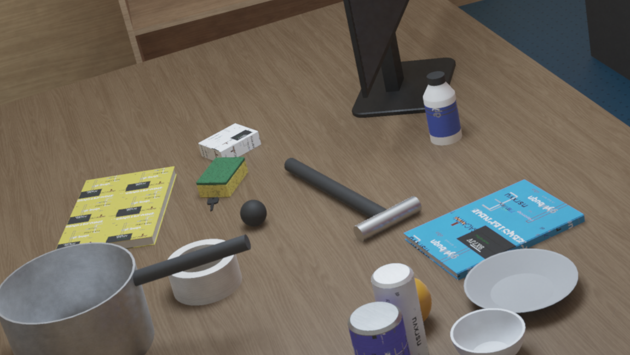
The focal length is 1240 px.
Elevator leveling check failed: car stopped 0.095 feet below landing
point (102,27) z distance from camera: 14 feet
